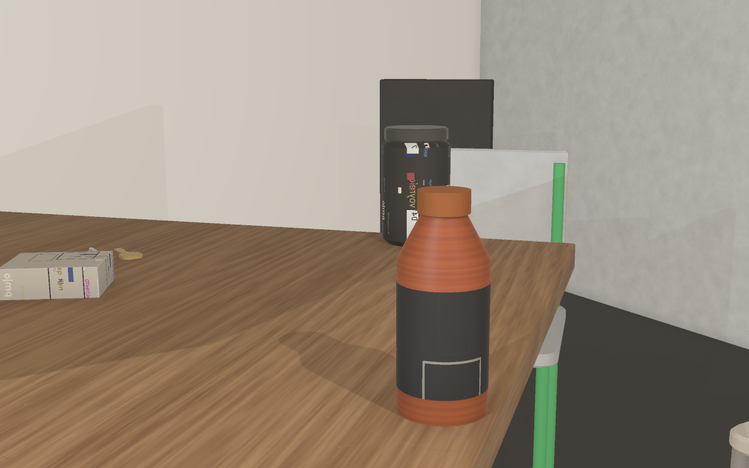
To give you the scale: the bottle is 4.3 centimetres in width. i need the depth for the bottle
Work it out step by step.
Actual size = 4.3 cm (your figure)
Edge pixels: (396, 306), (490, 306)
Size in pixels = 490 - 396 = 94 px
Focal length ≈ 870 px
Depth = focal length · actual size / size in pixels = 870 · 4.3 / 94 = 39.8 cm
